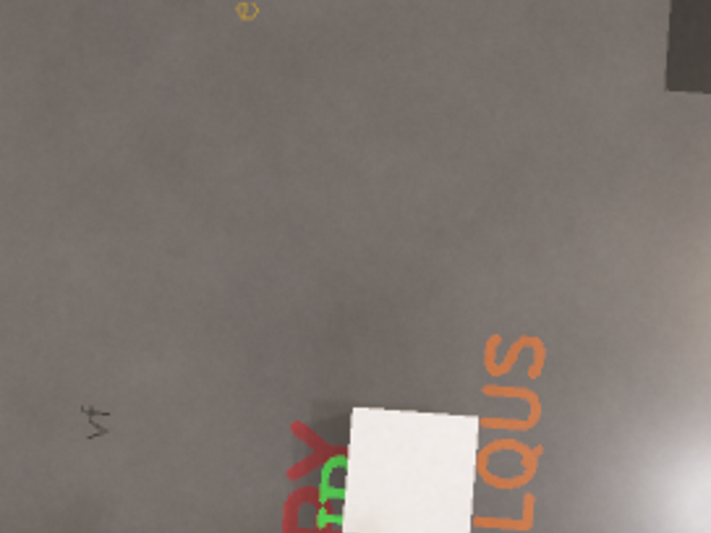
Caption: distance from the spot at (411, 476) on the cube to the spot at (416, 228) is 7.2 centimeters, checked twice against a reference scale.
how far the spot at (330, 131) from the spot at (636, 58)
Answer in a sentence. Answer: It comes to 8.5 centimeters.
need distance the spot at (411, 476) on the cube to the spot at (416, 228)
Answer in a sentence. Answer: I'll go with the given 7.2 centimeters.
